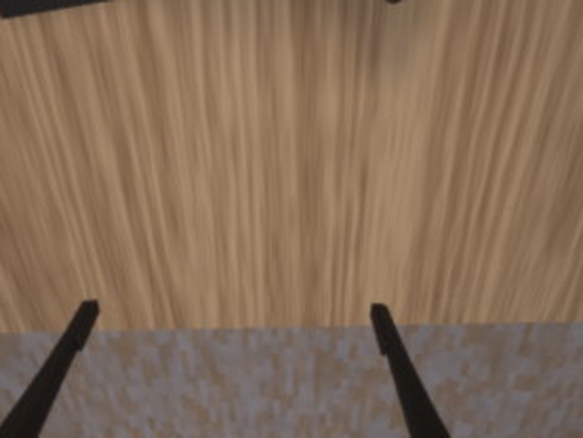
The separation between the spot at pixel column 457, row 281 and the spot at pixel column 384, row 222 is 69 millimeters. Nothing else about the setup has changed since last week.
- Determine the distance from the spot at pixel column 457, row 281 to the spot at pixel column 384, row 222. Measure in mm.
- 69 millimeters
